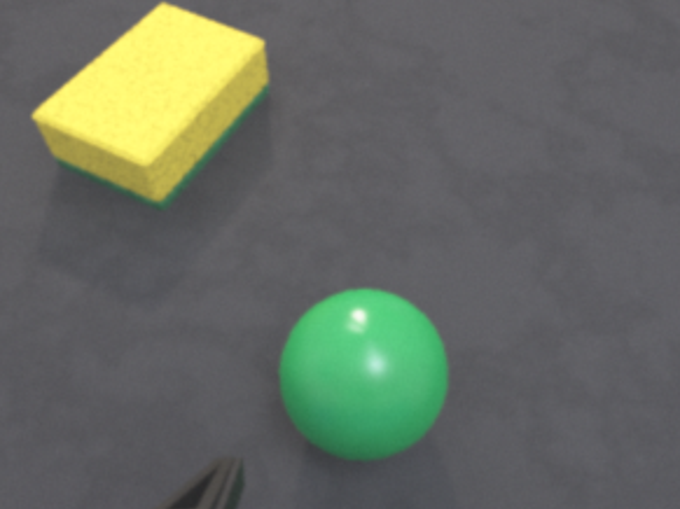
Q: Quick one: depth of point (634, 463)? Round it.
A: about 9 in
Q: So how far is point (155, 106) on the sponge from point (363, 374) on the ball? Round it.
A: about 6 in
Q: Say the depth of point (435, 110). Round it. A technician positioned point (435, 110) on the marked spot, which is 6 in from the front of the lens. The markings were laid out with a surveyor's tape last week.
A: 6 in
